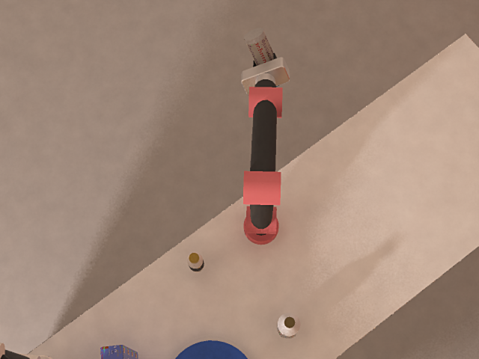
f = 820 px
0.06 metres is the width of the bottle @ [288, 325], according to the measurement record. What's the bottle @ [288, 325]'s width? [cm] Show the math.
Real size = 6.0 cm (from the question)
Answer: 6.0 cm
